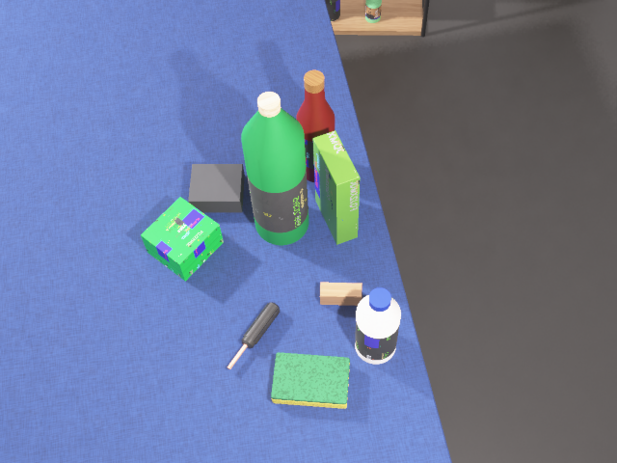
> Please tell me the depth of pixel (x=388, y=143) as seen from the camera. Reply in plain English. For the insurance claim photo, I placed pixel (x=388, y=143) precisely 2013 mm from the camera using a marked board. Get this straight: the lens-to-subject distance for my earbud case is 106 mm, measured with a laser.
Relative to the camera, pixel (x=388, y=143) sits at a depth of 2013 mm.
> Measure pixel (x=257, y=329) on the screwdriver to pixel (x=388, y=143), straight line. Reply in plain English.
Pixel (x=257, y=329) on the screwdriver and pixel (x=388, y=143) are 1009 mm apart.
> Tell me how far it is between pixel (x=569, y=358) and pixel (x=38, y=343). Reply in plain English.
Straight-line distance, pixel (x=569, y=358) to pixel (x=38, y=343): 1082 mm.
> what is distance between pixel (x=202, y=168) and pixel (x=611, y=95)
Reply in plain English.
From pixel (x=202, y=168) to pixel (x=611, y=95) it is 1254 mm.
